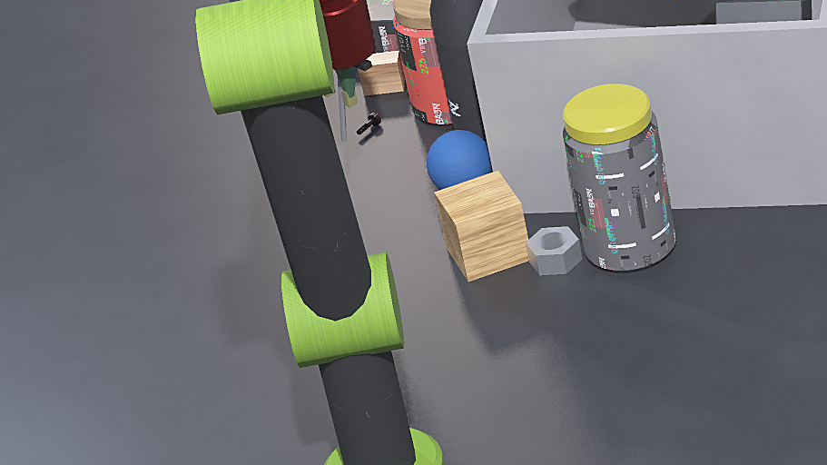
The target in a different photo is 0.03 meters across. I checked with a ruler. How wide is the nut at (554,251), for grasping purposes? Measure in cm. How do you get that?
Distance ≈ 223.8 cm
Opposite edges: (529, 255), (579, 246)
Size in pixels = √((579 − 529)² + (255 − 246)²) = 51 px
Focal length ≈ 2750 px
True size = distance × size in pixels ÷ focal length = 223.8 × 51 ÷ 2750 = 4.2 cm
